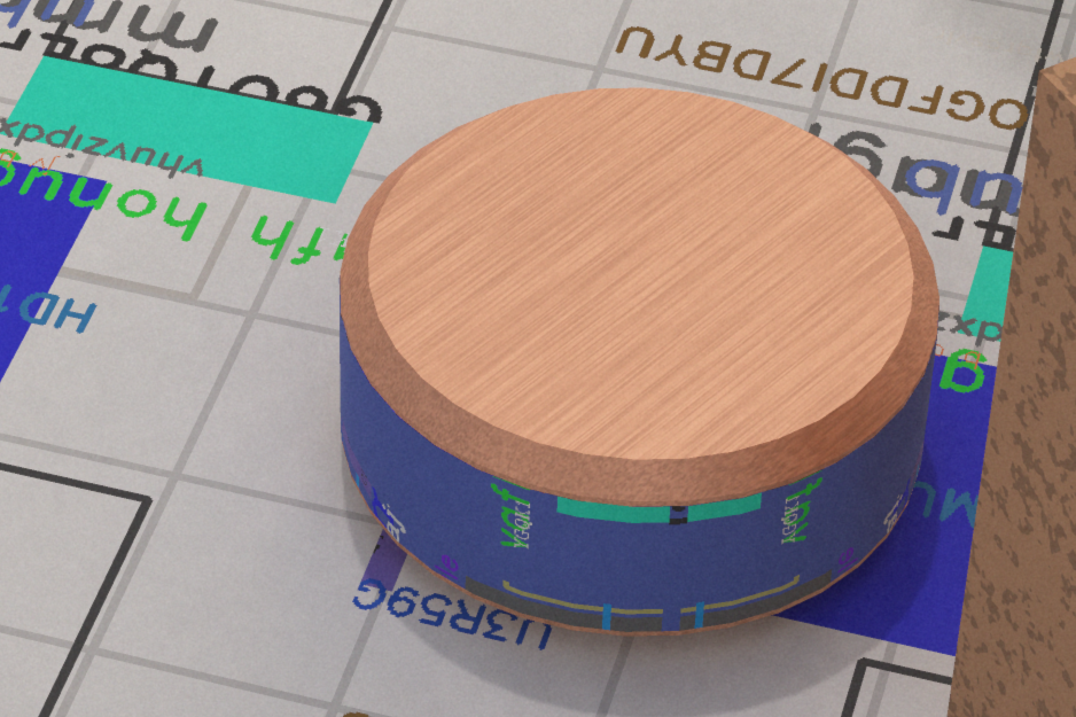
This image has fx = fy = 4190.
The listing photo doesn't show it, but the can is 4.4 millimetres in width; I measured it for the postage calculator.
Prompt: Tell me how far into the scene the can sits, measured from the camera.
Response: 577 millimetres.

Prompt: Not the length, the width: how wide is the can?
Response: That 4.4 millimetres doesn't fit this picture. I'd estimate 83 millimetres.

